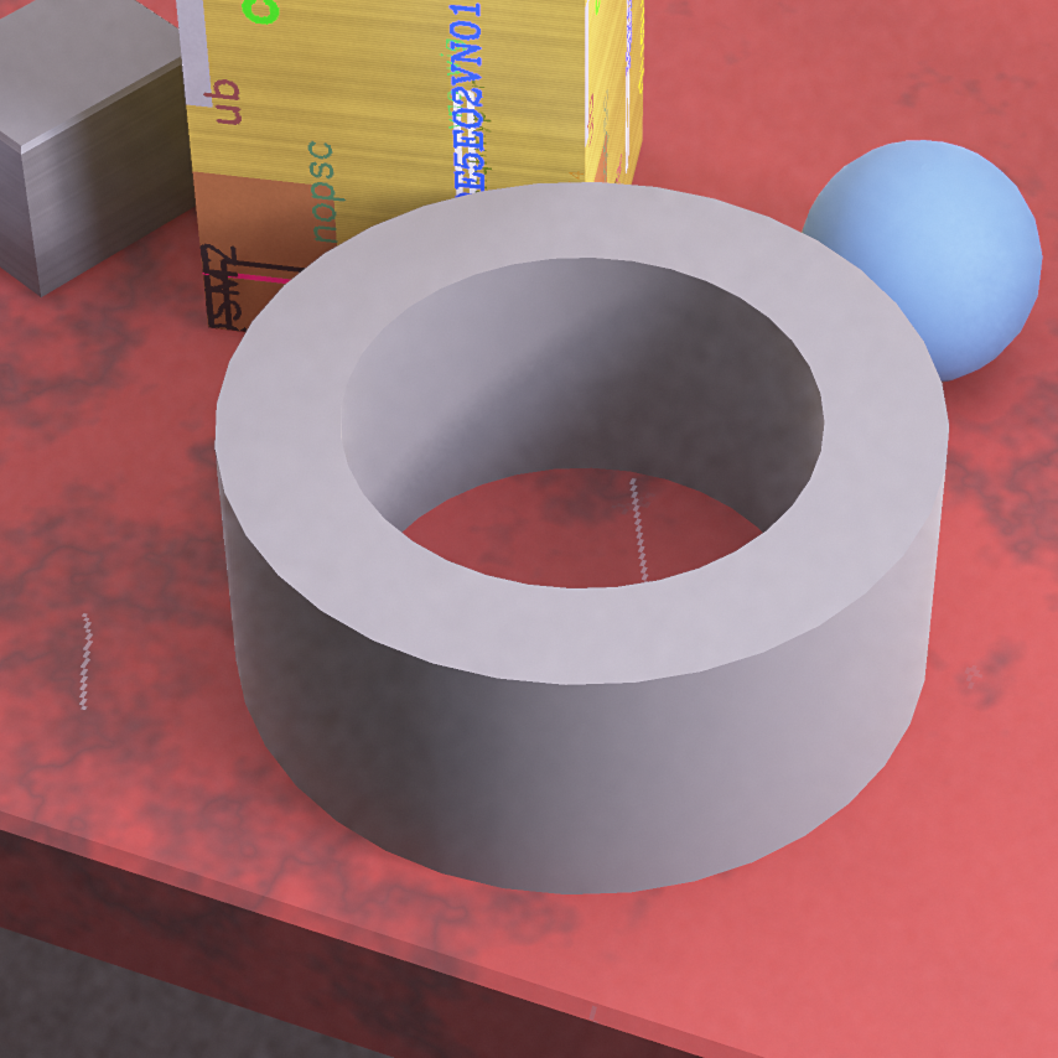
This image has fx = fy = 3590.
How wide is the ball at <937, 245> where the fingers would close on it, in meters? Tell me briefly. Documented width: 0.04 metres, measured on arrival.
0.04 metres

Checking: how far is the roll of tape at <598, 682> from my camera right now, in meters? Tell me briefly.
Depth: 0.51 metres.

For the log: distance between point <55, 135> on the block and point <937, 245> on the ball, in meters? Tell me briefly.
Straight line: 0.15 metres.

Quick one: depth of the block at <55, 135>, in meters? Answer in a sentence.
The depth is 0.62 metres.

